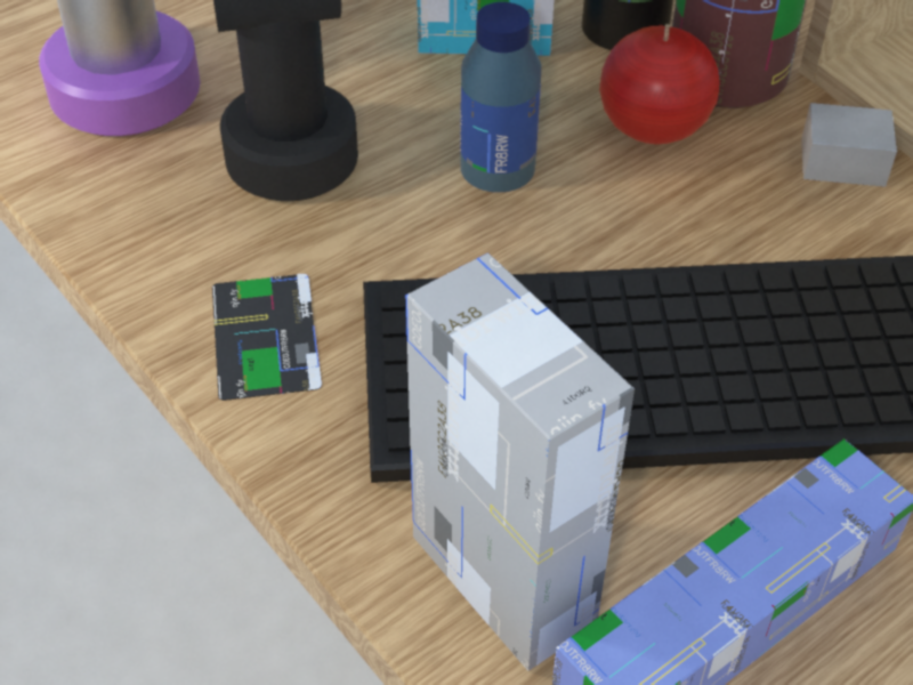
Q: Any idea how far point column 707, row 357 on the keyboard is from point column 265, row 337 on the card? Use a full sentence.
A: From point column 707, row 357 on the keyboard to point column 265, row 337 on the card it is 9.3 in.
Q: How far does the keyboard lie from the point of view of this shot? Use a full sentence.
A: In camera coordinates, the keyboard has a depth of 28.2 in.
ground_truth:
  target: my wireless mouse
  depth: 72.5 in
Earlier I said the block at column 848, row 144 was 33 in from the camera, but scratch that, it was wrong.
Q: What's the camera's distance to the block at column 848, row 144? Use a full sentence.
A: The range from the camera to the block at column 848, row 144 is 32 in.
